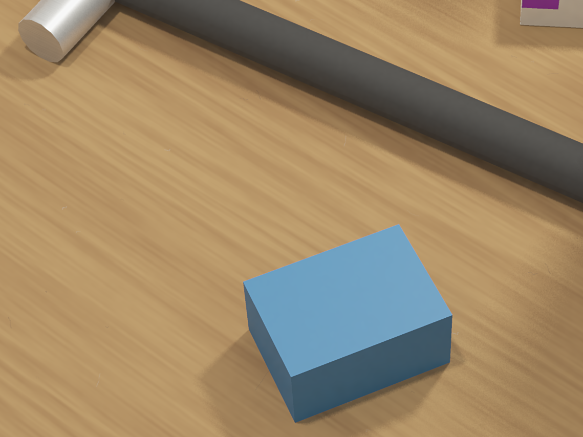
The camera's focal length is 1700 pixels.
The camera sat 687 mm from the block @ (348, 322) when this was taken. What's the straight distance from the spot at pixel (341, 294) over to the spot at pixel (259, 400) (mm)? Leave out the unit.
58
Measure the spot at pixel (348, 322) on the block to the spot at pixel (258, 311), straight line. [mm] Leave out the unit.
37
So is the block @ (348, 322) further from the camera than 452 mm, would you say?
Yes
